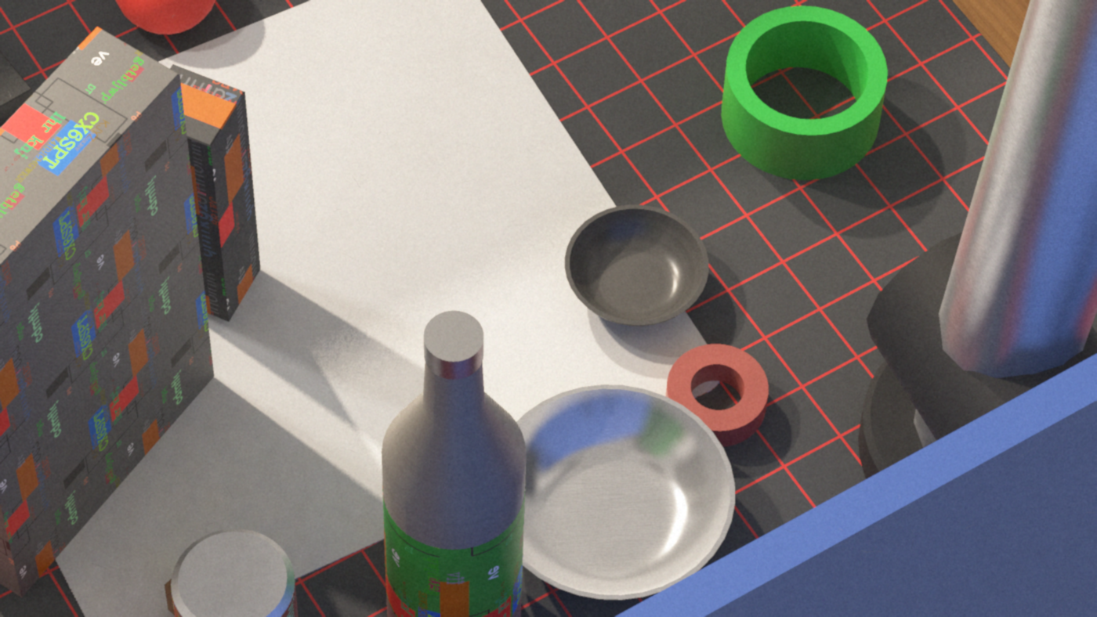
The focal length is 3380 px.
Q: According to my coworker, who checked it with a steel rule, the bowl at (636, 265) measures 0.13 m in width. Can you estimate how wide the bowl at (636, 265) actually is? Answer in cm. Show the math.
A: Physical size = 13.0 cm (as stated)
So the width is 13.0 cm.
